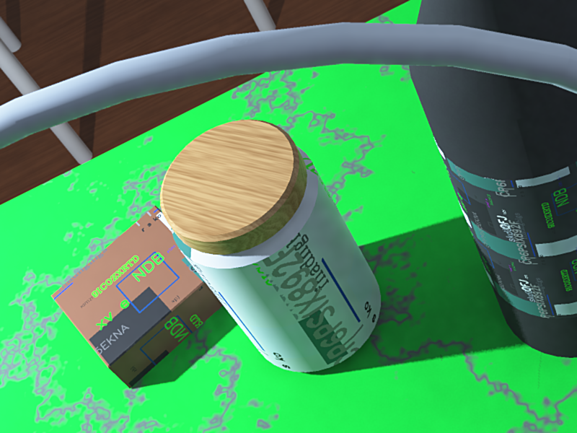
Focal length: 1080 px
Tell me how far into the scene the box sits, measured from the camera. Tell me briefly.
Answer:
Somewhere near 61.1 cm.
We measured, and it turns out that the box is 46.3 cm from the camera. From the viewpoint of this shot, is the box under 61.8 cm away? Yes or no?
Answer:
yes
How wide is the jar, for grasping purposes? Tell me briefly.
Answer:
5.5 cm
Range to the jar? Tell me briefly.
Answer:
36.9 cm from the camera.
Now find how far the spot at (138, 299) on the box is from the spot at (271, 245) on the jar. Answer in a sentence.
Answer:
It comes to 11.4 cm.
